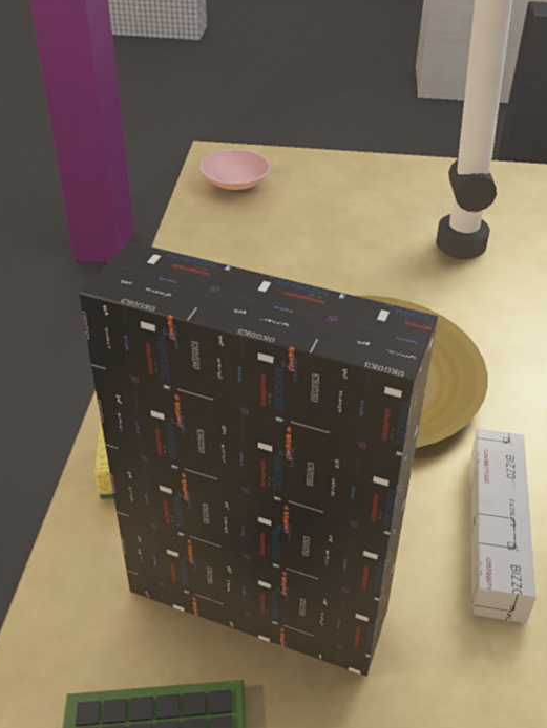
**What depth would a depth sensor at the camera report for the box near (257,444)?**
527 mm

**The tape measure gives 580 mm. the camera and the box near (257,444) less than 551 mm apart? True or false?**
false

